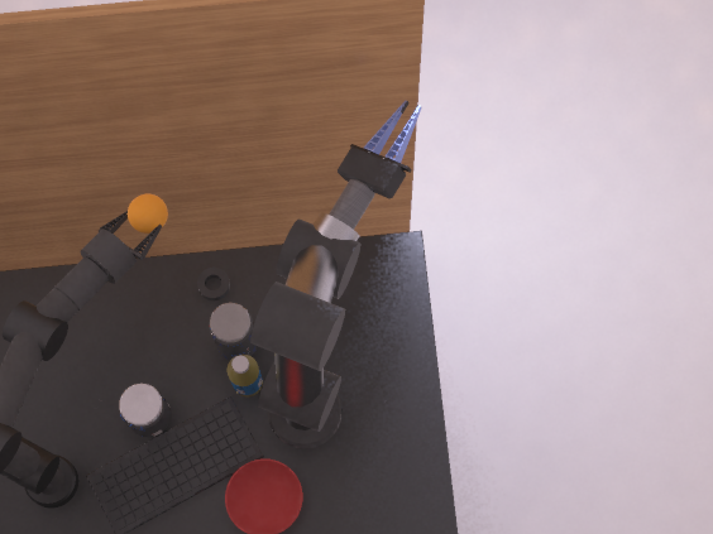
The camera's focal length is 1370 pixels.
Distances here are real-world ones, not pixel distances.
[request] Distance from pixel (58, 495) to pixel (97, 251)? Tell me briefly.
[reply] The Euclidean distance from pixel (97, 251) to pixel (58, 495) measures 1.7 ft.
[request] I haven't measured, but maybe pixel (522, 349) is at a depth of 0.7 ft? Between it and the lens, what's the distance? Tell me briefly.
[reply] Pixel (522, 349) has a depth from the camera of 10.9 ft.
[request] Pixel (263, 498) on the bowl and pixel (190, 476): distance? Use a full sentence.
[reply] The distance from pixel (263, 498) on the bowl to pixel (190, 476) is 0.5 ft.
